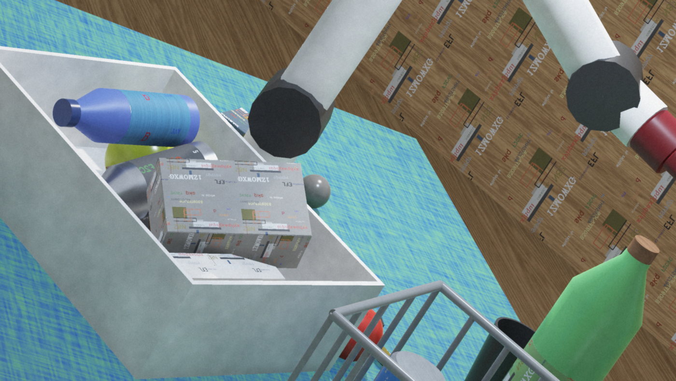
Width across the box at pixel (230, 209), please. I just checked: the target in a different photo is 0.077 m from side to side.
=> About 0.1 m.
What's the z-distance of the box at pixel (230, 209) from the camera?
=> About 2.2 m.
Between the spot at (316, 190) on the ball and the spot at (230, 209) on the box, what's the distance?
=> 0.4 m or so.
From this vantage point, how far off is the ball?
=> Estimated at 2.6 m.
